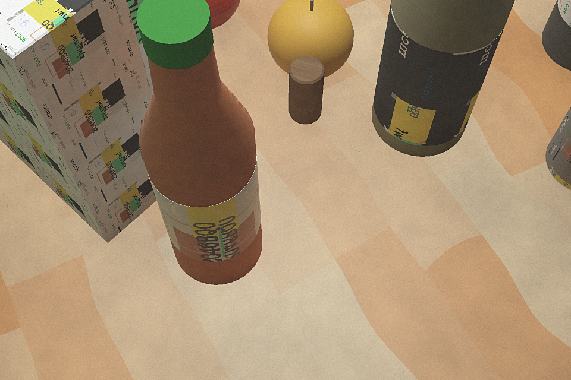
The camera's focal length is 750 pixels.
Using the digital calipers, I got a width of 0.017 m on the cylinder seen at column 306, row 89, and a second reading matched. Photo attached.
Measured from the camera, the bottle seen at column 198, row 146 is 0.264 m away.
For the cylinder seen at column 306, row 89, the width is 0.017 m.
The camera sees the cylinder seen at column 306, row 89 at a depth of 0.379 m.
